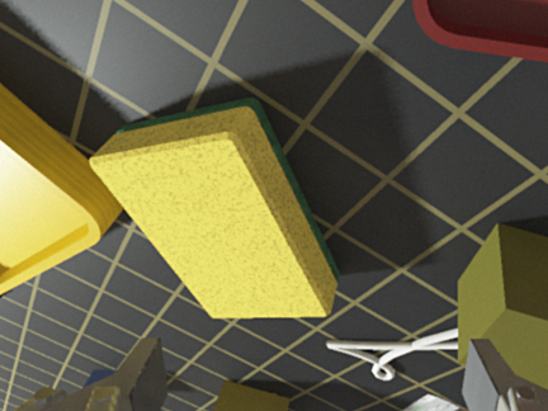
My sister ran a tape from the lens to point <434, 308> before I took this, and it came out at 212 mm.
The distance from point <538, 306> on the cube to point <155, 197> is 141 mm.
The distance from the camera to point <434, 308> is 212 mm.
